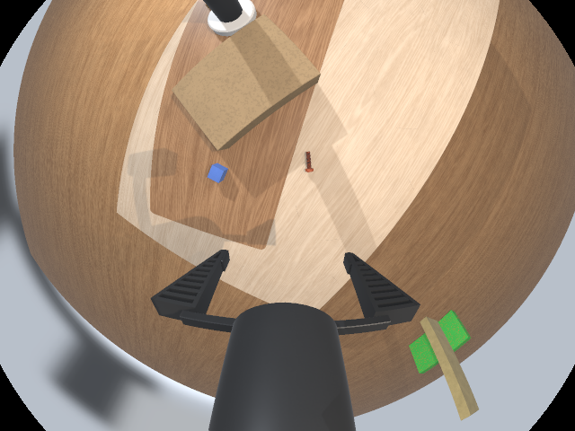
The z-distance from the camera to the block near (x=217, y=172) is 33.2 cm.
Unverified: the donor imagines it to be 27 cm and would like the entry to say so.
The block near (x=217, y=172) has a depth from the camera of 33.2 cm.
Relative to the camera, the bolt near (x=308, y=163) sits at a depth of 33.4 cm.
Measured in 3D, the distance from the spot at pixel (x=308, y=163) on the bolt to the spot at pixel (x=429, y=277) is 142.9 cm.
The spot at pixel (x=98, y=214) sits 114.8 cm from the camera.
